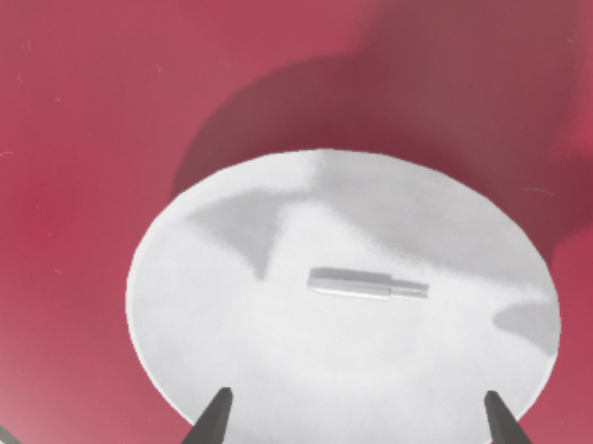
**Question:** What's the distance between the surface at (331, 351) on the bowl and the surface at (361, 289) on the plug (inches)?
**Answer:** approx. 1.9 inches

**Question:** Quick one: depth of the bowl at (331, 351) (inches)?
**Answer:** approx. 7.2 inches

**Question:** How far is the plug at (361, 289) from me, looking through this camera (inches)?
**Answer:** approx. 6 inches

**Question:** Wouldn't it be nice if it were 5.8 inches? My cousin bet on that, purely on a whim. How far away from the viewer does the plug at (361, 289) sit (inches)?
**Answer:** approx. 6 inches

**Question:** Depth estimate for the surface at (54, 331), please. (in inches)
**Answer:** approx. 9.2 inches

